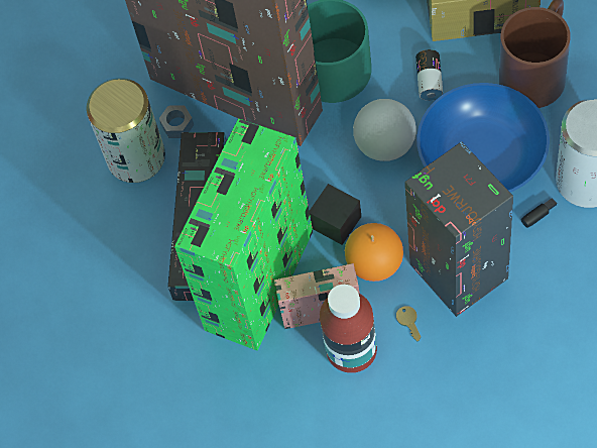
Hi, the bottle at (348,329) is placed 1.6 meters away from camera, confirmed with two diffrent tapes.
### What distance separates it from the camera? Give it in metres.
1.6 meters

